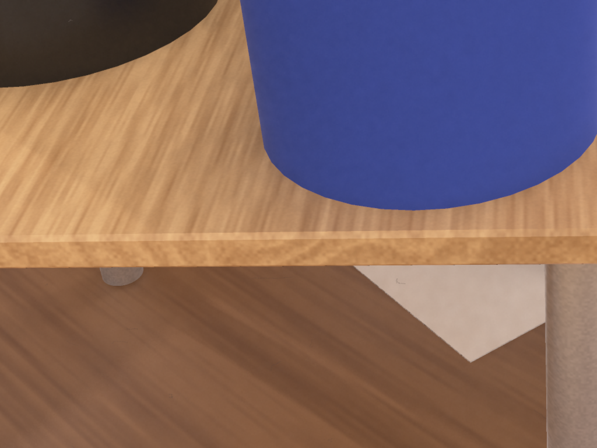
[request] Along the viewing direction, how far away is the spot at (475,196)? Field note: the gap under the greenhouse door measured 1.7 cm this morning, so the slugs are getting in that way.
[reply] 22.9 cm
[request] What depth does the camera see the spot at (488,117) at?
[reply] 22 cm
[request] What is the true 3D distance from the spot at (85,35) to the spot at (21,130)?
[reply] 2.9 cm
